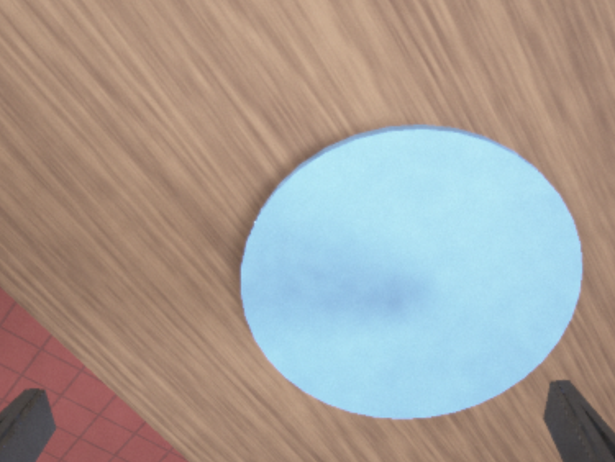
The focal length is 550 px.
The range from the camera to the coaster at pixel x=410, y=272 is 14 centimeters.
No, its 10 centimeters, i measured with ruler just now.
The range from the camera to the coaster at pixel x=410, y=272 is 10 centimeters.
